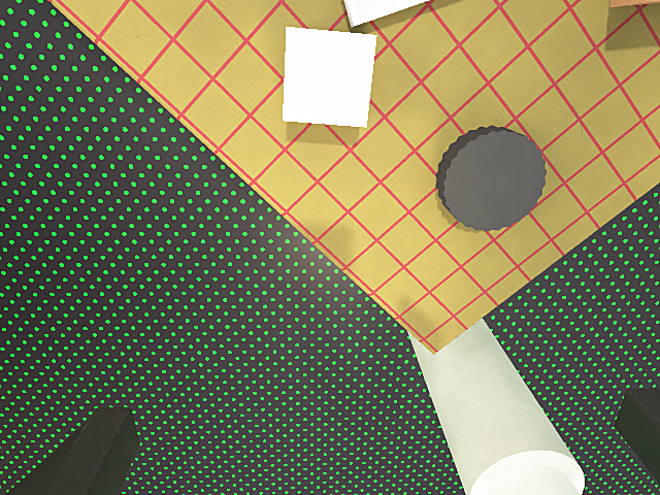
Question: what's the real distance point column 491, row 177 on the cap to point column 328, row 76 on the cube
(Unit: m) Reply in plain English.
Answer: About 0.108 m, straight-line.

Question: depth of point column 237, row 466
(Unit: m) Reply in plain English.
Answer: Maybe 1.471 m.

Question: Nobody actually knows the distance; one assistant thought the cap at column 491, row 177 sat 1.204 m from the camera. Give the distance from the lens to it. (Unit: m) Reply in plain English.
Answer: Depth: 0.248 m.

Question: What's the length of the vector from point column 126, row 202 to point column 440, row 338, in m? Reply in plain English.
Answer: approx 0.993 m

